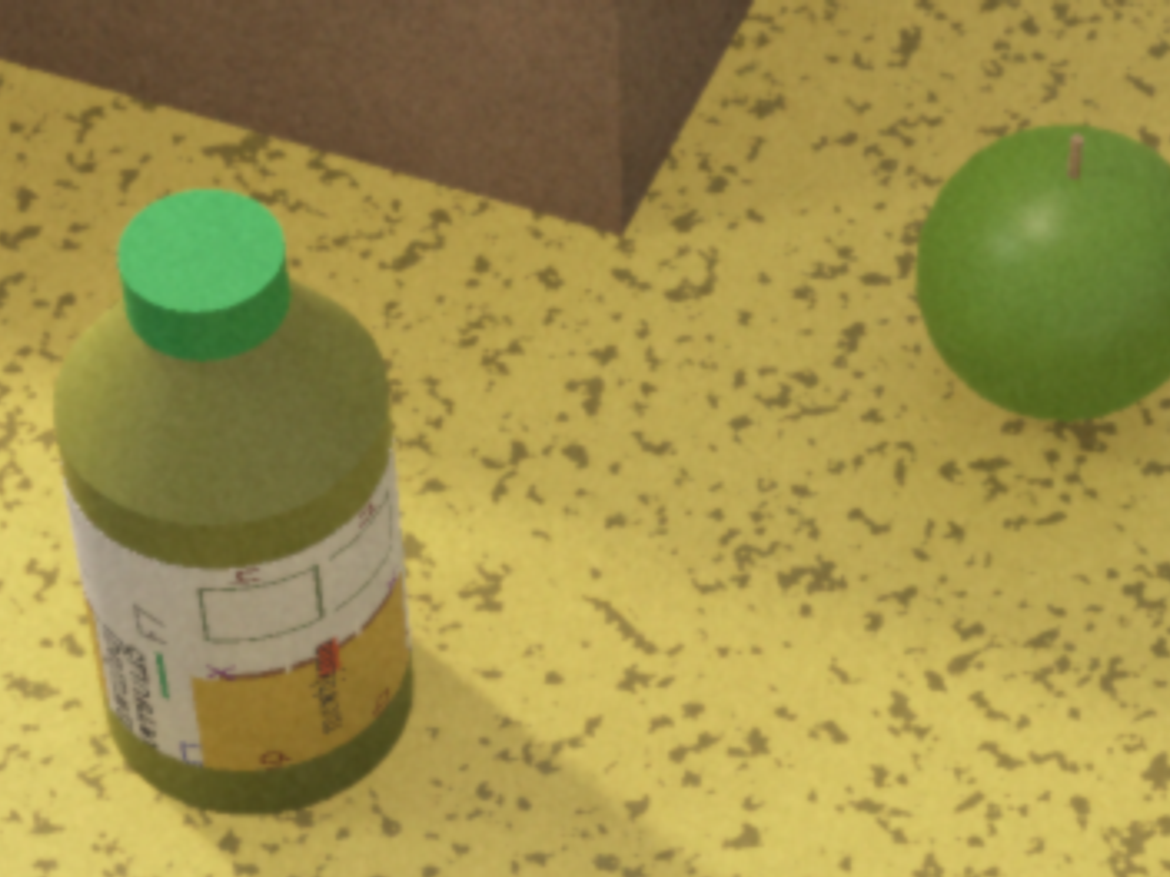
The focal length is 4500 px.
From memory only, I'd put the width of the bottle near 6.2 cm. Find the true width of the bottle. 6.1 cm or so.
